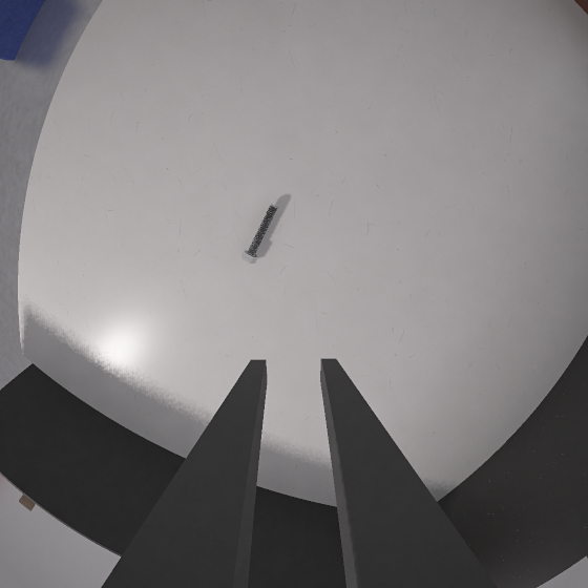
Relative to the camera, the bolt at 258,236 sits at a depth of 30.8 centimetres.
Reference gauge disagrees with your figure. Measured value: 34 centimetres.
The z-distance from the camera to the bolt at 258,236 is 34 centimetres.
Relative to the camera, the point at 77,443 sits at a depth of 44.7 centimetres.
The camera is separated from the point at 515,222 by 32.1 centimetres.
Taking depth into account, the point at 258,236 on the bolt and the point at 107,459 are 57.6 centimetres apart.
